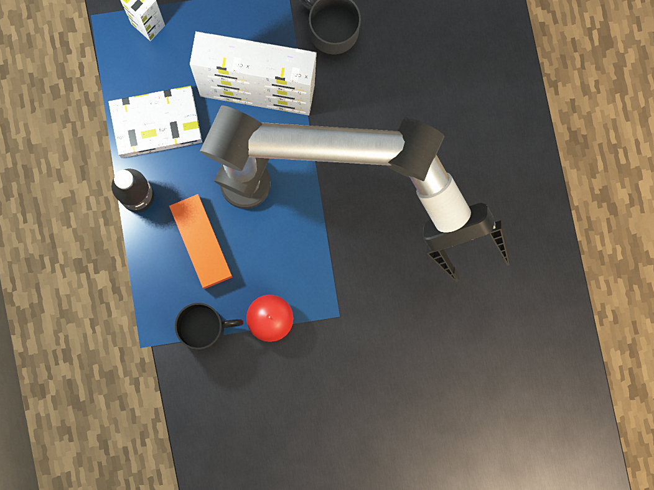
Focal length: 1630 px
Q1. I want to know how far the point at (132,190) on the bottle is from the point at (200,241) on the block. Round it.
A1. Approximately 0.2 m.

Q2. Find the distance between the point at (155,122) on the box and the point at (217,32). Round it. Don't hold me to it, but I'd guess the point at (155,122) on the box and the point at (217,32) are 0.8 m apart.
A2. Approximately 0.2 m.

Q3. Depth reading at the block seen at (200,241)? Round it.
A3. It's 2.8 m away.

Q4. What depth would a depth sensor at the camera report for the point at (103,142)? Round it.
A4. That's 3.6 m.

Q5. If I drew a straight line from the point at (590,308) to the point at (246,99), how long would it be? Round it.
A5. My estimate is 0.7 m.

